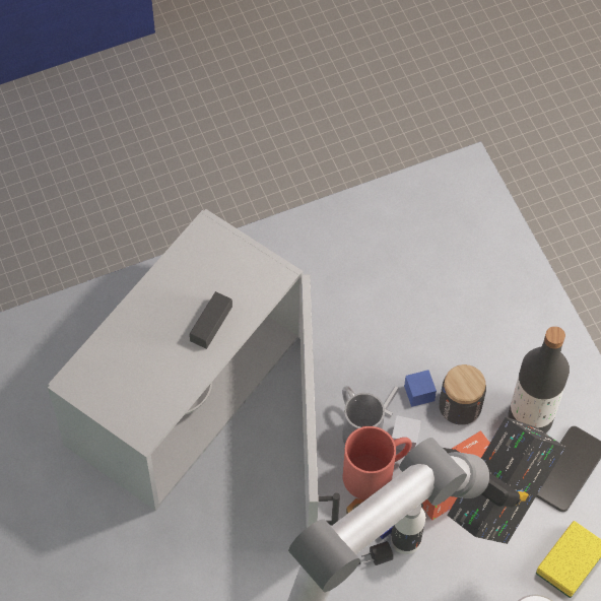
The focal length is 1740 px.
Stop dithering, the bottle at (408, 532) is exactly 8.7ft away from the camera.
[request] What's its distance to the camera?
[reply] Depth: 8.7ft.
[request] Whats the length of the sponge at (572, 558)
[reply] 0.3ft.
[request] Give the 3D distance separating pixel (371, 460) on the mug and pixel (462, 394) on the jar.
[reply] 0.6ft
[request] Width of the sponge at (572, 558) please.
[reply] 0.2ft wide.
